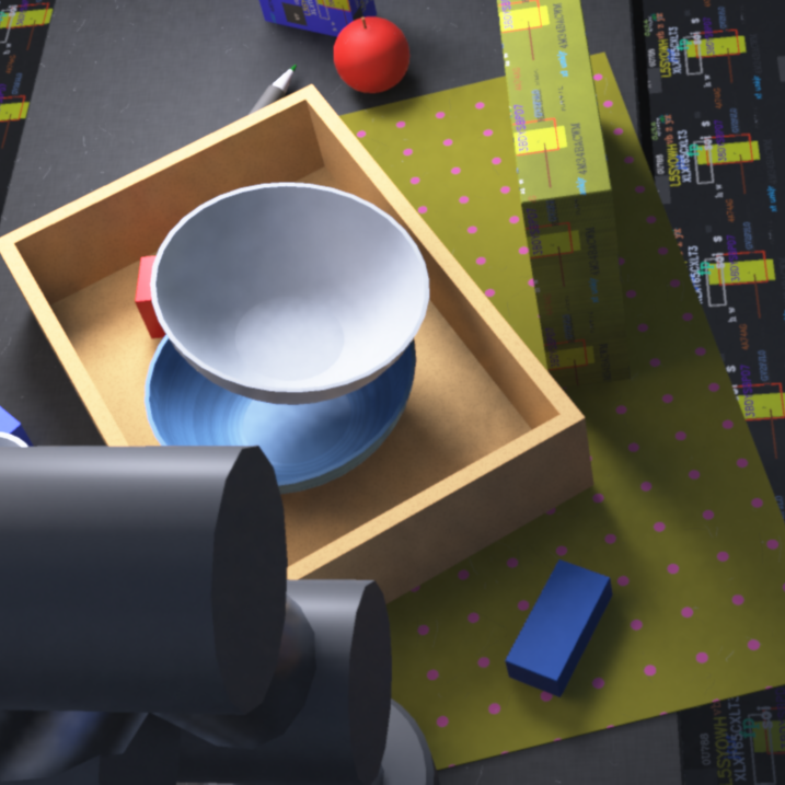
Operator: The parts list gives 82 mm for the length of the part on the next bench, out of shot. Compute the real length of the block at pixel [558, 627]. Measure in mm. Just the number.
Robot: 80
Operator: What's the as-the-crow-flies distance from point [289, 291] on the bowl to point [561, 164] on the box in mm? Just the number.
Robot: 237
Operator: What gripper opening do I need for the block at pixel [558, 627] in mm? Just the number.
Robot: 38
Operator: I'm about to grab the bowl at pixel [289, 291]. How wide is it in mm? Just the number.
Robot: 178
